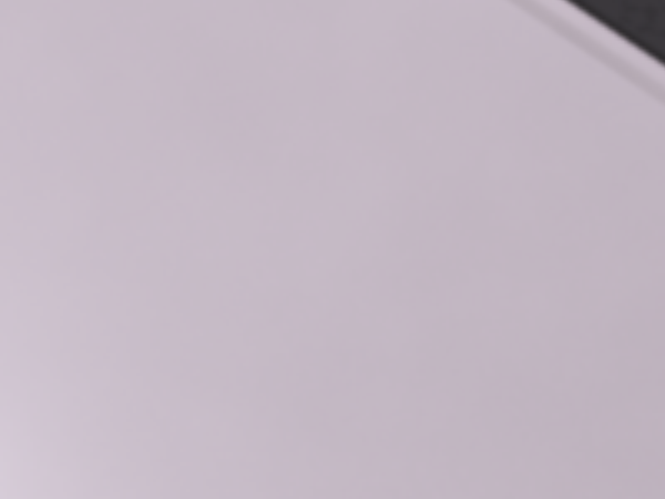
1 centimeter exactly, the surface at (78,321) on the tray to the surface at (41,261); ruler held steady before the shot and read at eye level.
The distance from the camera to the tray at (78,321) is 25.8 centimeters.
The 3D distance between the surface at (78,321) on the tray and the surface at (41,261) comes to 1 centimeter.
